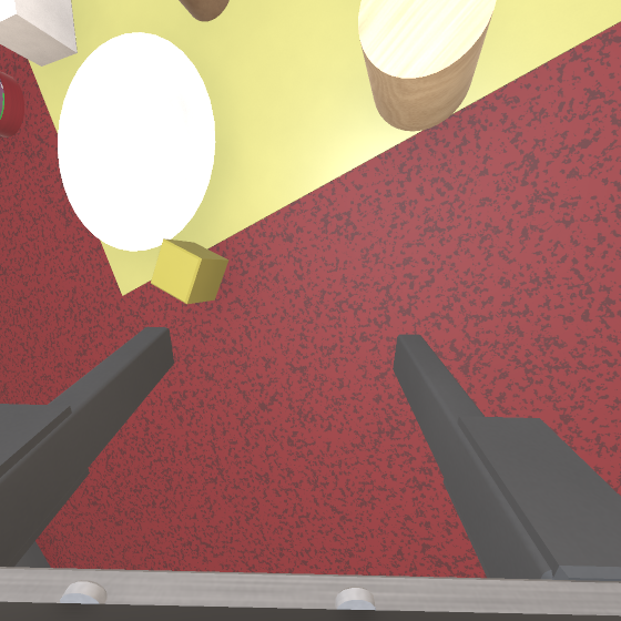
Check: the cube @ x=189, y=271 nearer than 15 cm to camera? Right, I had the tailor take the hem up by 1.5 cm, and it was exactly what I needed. No.
